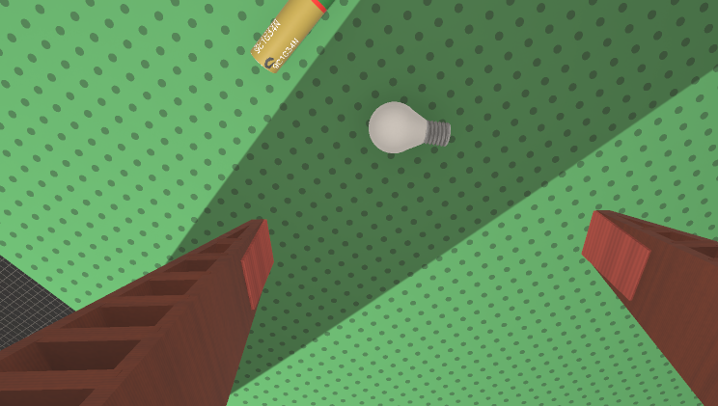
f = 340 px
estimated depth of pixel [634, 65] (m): 0.161
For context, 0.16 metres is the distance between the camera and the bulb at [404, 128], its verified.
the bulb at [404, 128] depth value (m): 0.16
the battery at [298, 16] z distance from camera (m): 0.149
